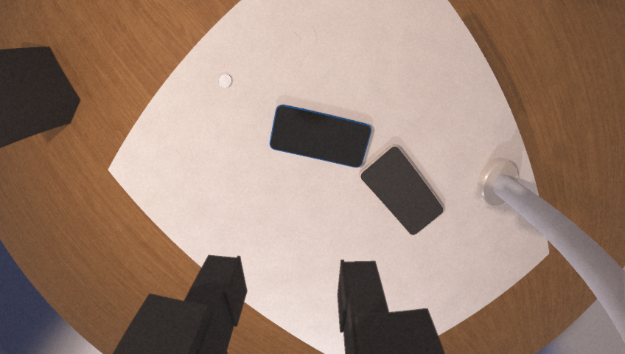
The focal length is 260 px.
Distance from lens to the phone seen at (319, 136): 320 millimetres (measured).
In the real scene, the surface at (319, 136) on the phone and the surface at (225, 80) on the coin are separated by 142 millimetres, point to point.
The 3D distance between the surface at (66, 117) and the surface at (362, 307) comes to 1580 millimetres.
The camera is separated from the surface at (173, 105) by 314 millimetres.
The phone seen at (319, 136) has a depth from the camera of 320 millimetres.
